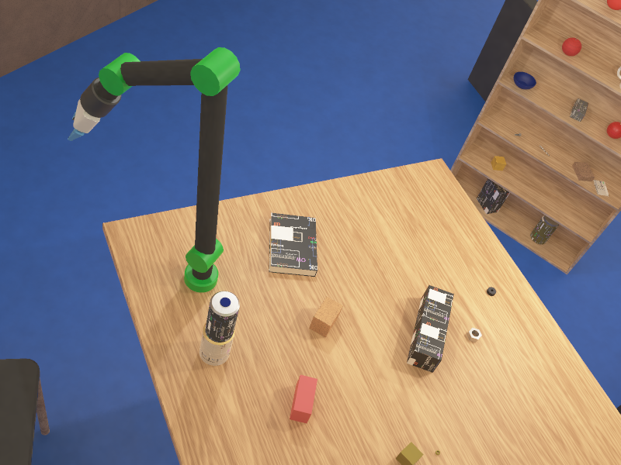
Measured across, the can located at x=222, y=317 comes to 0.06m.
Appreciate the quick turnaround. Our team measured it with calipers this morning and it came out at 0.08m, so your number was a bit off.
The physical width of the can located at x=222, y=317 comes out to 0.08m.
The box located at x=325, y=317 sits 2.29m from the camera.
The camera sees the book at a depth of 2.5m.
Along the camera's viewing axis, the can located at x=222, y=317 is 1.97m out.
